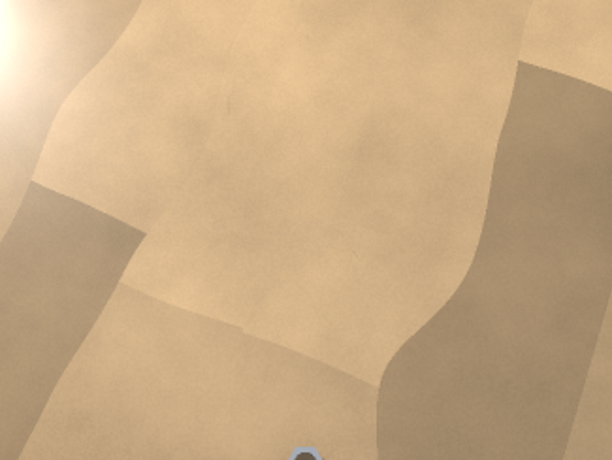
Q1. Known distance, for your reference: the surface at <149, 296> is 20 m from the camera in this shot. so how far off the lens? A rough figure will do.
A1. Roughly 20 centimeters. The 20 m figure must have the wrong number or unit.

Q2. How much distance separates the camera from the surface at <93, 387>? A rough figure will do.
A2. 19 centimeters

